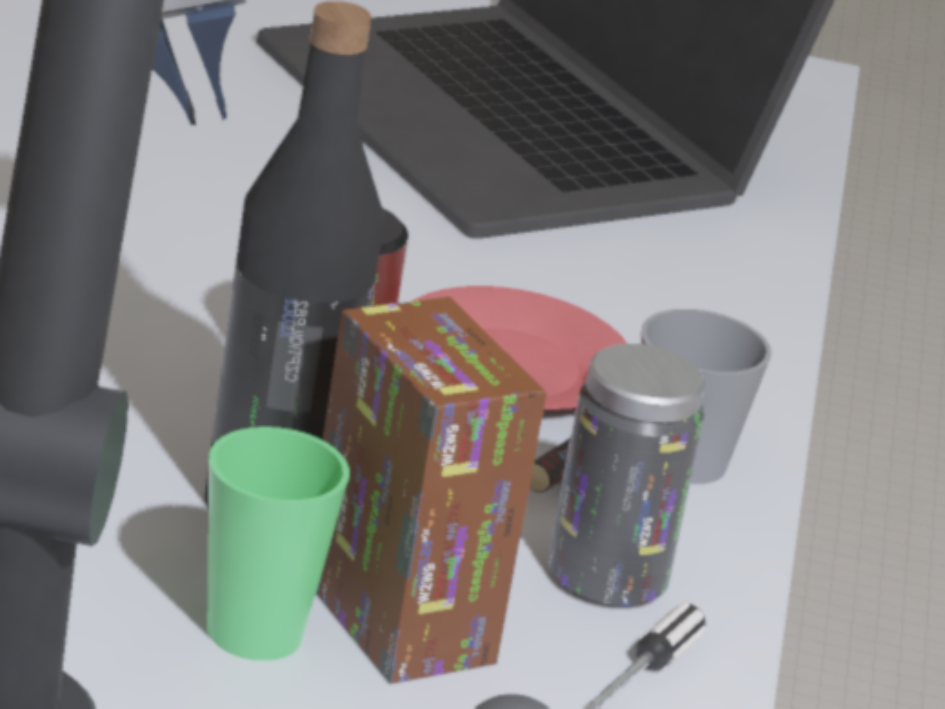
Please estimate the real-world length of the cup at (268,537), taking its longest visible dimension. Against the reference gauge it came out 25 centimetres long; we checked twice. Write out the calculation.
True span ≈ 25.0 cm (given)
There's nothing to calculate: the length is 25.0 cm.
